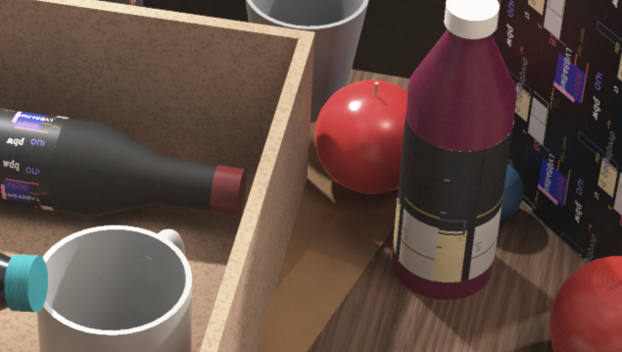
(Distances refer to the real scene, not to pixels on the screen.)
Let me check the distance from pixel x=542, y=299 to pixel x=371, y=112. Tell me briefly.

The 3D distance between pixel x=542, y=299 and pixel x=371, y=112 comes to 159 millimetres.

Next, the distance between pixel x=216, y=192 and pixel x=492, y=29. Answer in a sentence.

A string stretched from pixel x=216, y=192 to pixel x=492, y=29 would measure 216 millimetres.

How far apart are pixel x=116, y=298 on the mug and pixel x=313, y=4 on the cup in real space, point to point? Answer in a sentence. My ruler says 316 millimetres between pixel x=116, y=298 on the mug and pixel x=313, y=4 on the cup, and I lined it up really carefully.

The straight-line distance between pixel x=116, y=298 on the mug and pixel x=313, y=4 on the cup is 316 millimetres.

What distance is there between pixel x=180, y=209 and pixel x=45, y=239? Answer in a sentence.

In the real scene, pixel x=180, y=209 and pixel x=45, y=239 are separated by 90 millimetres, point to point.

